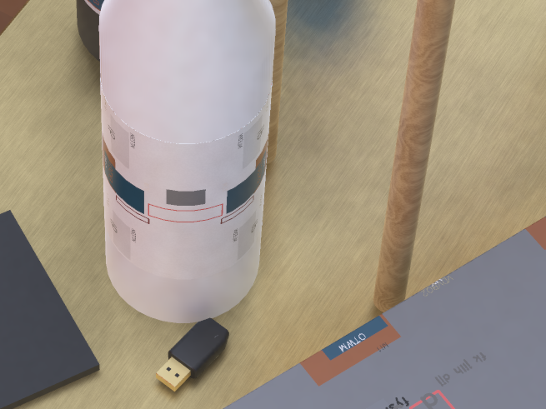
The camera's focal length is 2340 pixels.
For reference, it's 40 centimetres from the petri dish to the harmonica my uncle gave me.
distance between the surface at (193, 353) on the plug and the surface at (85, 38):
20 centimetres
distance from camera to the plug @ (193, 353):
111.4 centimetres
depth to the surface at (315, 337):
113.4 centimetres
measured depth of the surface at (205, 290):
111.3 centimetres
